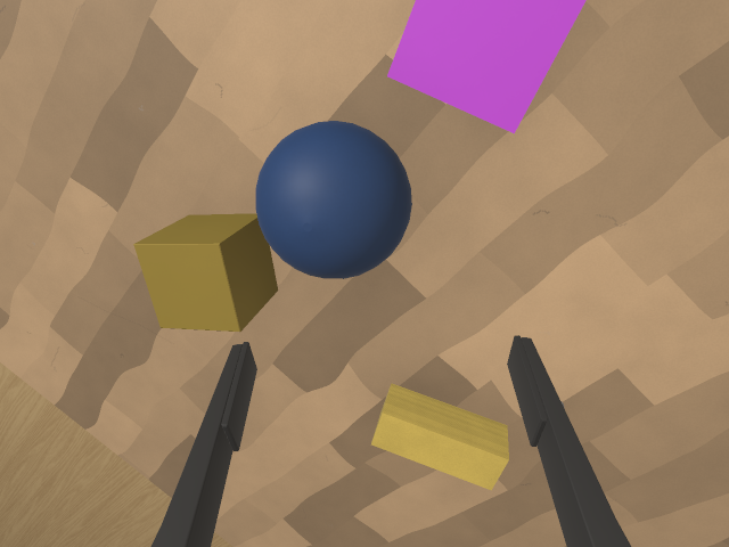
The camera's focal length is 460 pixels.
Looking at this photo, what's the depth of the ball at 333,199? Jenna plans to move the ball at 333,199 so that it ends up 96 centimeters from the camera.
16.5 centimeters

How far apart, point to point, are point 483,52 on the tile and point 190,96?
14.2 centimeters

